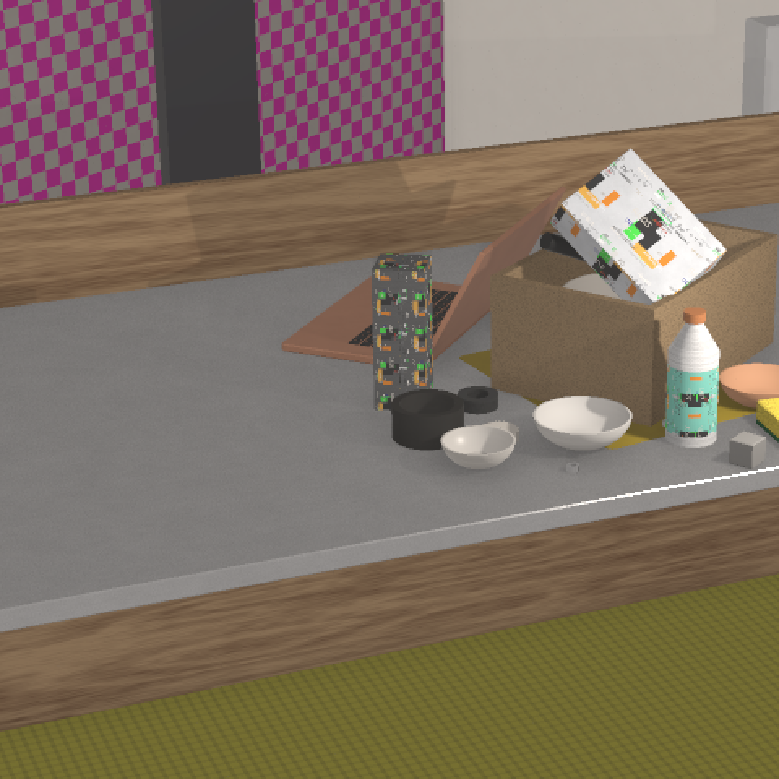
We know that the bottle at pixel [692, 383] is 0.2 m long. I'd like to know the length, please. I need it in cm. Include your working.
Real span = 20.0 cm (as stated)
There's nothing to calculate: the length is 20.0 cm.
